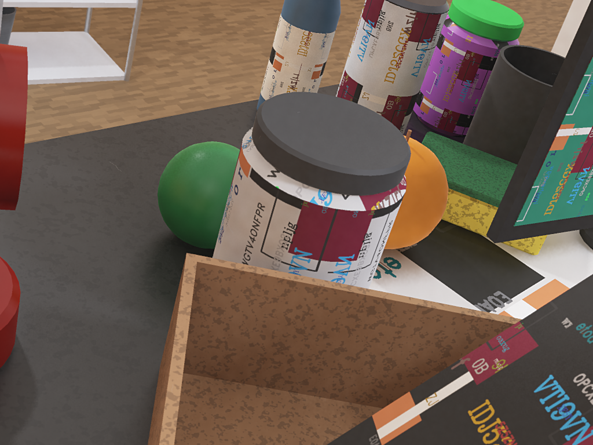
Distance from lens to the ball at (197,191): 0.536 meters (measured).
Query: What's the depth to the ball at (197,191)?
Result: 0.536 meters.
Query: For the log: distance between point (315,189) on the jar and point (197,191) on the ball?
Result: About 0.118 meters.
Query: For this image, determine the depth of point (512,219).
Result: About 0.508 meters.
